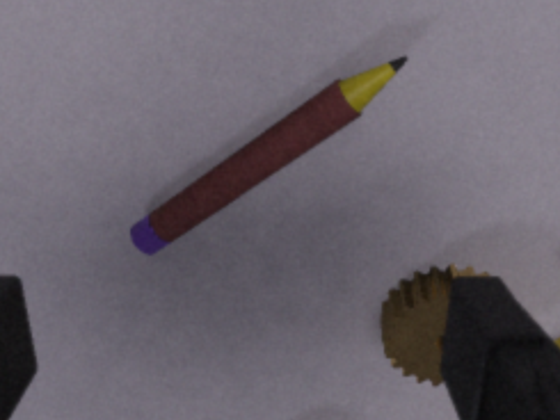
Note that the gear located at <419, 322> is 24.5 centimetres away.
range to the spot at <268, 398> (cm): 30.6
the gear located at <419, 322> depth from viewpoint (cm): 24.5
